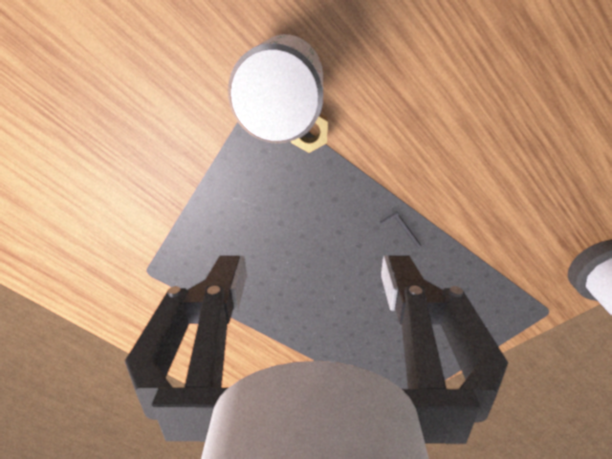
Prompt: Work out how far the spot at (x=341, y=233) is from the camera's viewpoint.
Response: The z-distance from the camera to the spot at (x=341, y=233) is 46.4 centimetres.

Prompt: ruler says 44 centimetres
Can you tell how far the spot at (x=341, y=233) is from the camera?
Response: The range from the camera to the spot at (x=341, y=233) is 44 centimetres.

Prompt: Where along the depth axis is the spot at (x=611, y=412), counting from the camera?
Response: Measured from the camera, the spot at (x=611, y=412) is 161.6 centimetres away.

